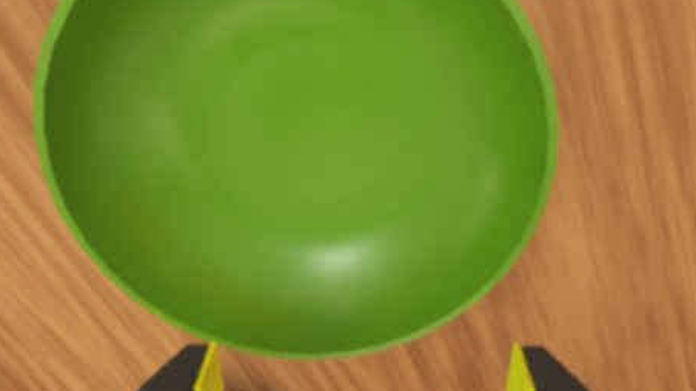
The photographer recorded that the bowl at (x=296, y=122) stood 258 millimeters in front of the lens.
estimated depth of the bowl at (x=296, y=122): 258 millimeters
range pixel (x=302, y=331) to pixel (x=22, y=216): 162 millimeters
